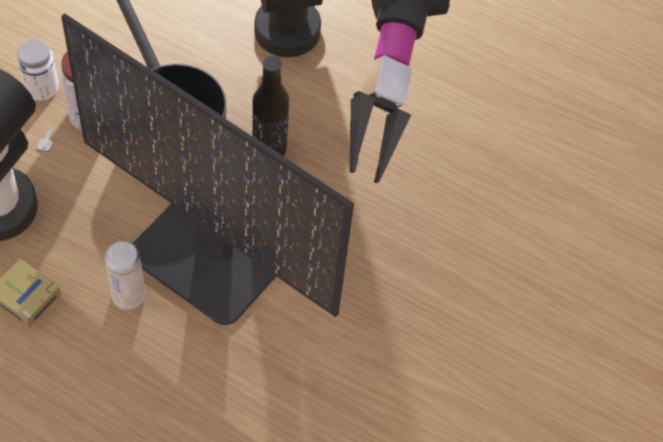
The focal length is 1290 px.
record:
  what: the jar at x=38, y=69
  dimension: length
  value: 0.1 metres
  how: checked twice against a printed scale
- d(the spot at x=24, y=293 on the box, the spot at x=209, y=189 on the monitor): 0.3 metres
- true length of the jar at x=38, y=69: 0.1 metres
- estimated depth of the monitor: 1.7 metres
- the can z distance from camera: 1.8 metres
